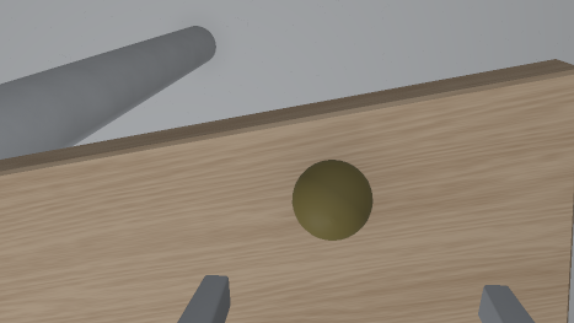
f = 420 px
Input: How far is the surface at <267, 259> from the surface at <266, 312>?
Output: 40 mm or so.
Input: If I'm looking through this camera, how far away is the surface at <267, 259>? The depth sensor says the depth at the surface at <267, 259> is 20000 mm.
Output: I think there's been a mix-up: it looks like 248 mm, not 20000 mm.
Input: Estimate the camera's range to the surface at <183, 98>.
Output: It's about 1111 mm away.
